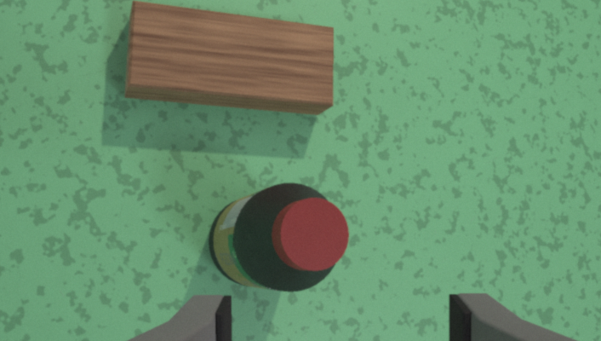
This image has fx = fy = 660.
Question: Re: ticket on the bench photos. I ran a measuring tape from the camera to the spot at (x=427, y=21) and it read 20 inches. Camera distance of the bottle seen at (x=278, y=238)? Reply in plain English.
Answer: 12.6 inches from the camera.

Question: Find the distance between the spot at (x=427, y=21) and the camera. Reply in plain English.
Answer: It's 20 inches, as stated.

